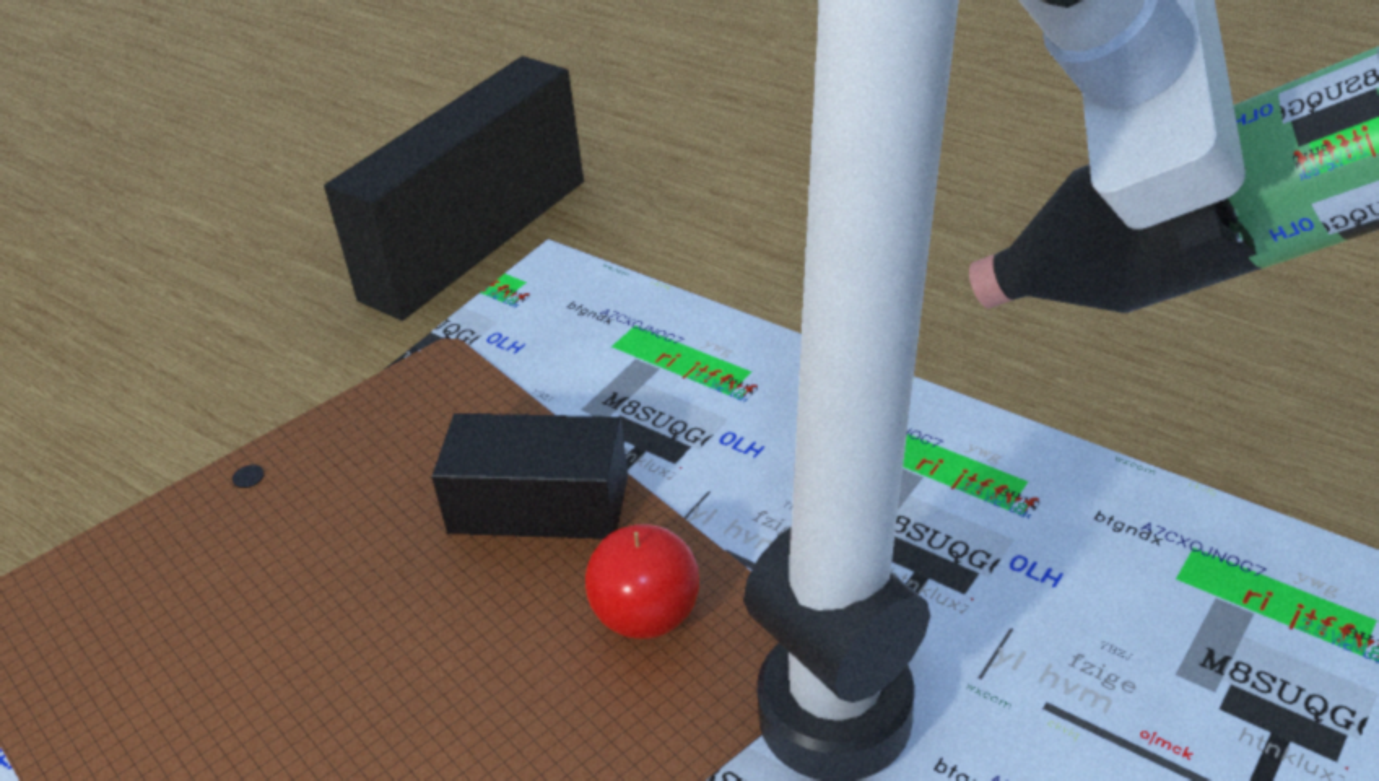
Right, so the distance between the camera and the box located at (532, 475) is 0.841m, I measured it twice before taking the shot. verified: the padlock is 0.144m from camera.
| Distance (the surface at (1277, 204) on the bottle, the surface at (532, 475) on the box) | 0.45m |
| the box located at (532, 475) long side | 0.123m |
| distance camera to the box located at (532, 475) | 0.841m |
